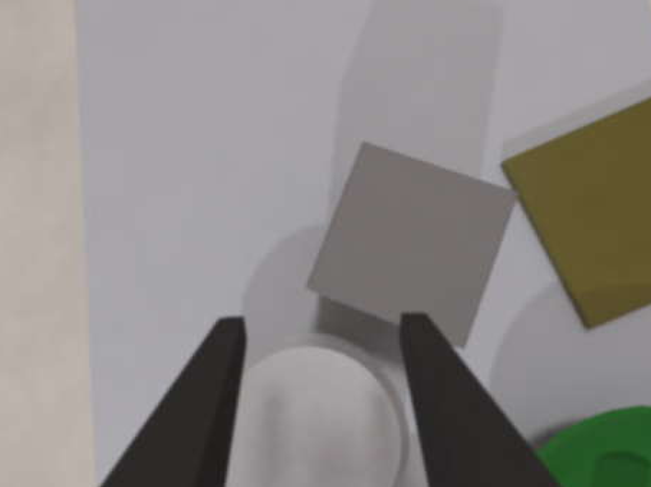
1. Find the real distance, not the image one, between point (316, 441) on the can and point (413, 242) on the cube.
9.2cm
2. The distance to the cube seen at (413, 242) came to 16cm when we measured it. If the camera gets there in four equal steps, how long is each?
4cm
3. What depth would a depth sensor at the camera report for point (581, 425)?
17cm
